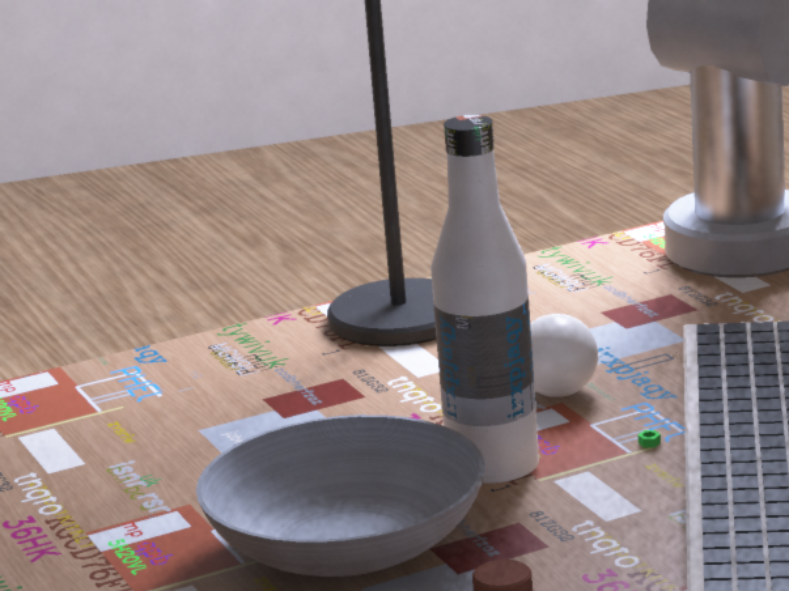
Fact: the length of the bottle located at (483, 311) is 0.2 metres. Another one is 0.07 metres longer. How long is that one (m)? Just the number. 0.27
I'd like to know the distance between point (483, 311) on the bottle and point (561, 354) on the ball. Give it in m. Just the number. 0.12
